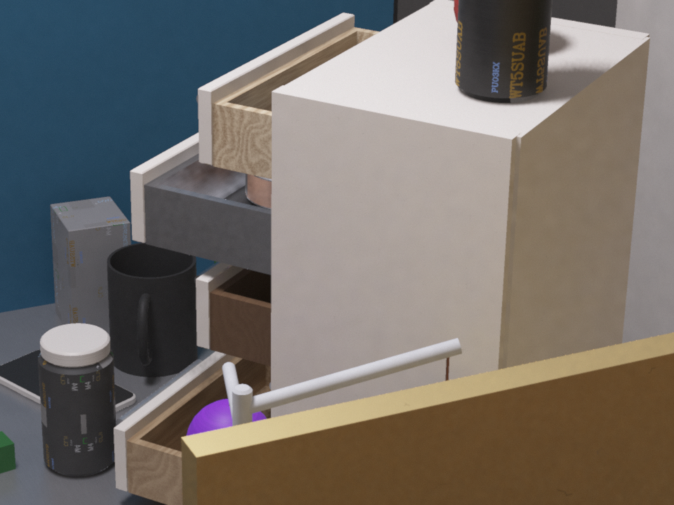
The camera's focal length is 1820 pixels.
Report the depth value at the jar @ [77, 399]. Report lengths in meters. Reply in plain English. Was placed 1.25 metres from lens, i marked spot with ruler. Measured from the camera, the jar @ [77, 399] is 1.25 metres away.
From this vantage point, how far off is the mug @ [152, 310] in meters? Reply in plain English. The distance between the lens and the mug @ [152, 310] is 1.39 metres.
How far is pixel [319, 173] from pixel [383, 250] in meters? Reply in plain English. A string stretched from pixel [319, 173] to pixel [383, 250] would measure 0.06 metres.
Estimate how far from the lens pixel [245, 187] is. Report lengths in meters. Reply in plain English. Seen from the camera, pixel [245, 187] lies at a depth of 1.22 metres.
